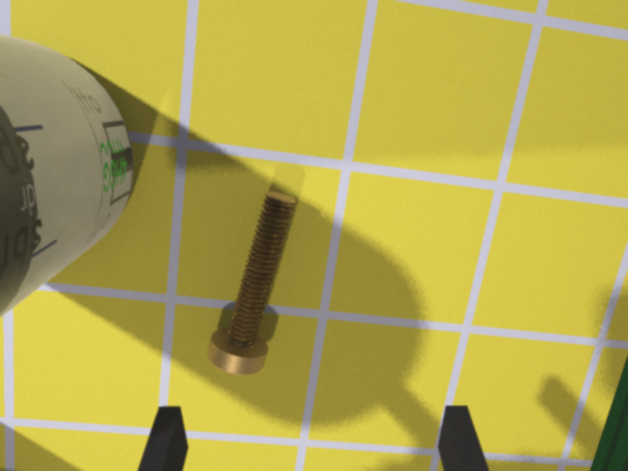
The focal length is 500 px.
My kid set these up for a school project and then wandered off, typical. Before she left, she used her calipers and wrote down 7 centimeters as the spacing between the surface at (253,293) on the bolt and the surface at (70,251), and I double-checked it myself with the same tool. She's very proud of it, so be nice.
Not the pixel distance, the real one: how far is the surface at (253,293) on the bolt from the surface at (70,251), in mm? It comes to 70 millimetres.
